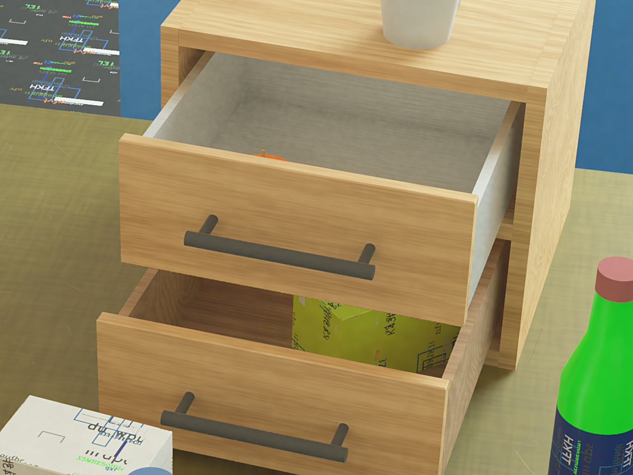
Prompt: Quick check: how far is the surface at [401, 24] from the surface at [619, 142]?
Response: The distance from the surface at [401, 24] to the surface at [619, 142] is 1.12 meters.

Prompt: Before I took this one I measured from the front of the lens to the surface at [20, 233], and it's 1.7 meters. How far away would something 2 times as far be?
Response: That would be 3.4 meters.

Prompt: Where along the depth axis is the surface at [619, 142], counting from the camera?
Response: The surface at [619, 142] is at a depth of 2.52 meters.

